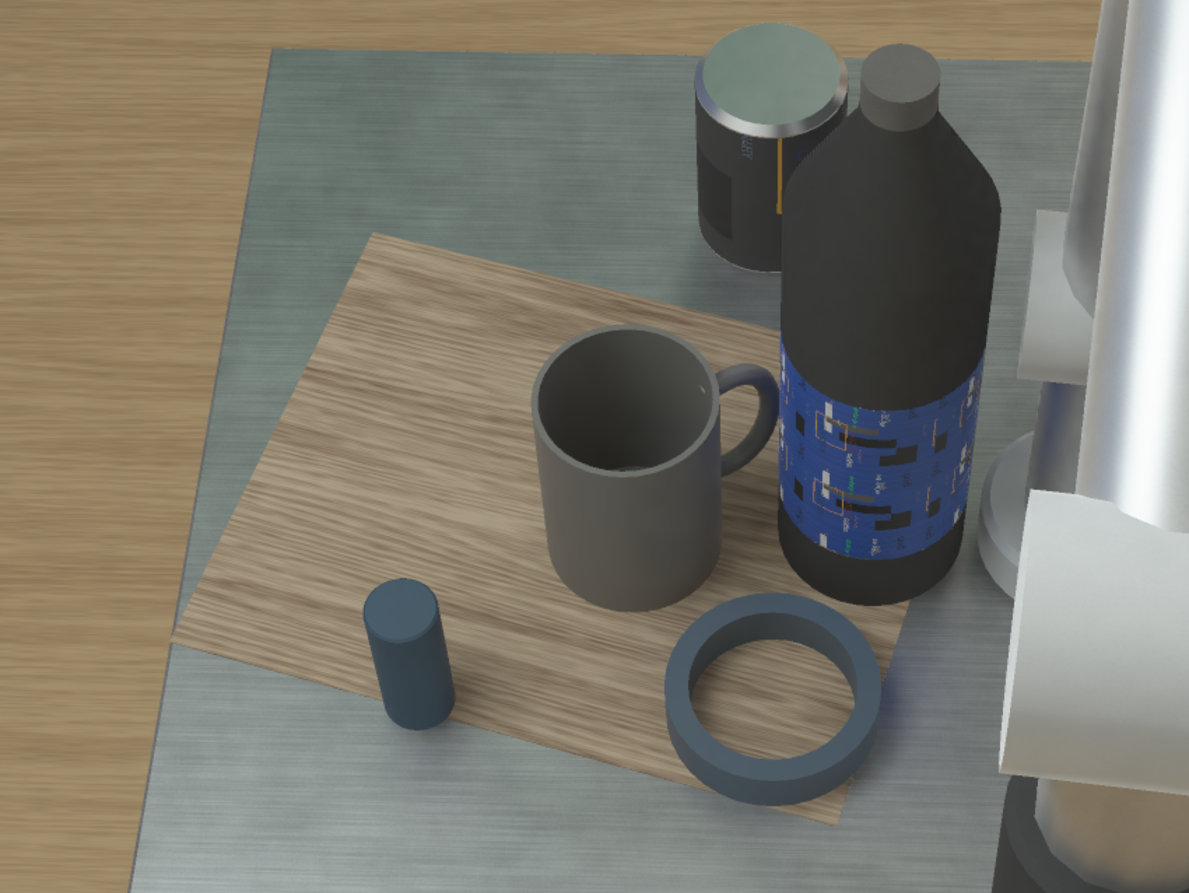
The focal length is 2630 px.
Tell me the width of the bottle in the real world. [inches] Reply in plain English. For the bottle, the width is 3.3 inches.
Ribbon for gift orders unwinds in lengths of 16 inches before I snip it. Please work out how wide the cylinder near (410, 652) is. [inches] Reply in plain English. The cylinder near (410, 652) has a width of 1.2 inches.
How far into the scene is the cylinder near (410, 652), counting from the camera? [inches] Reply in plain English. The scene depth at the cylinder near (410, 652) is 44.9 inches.
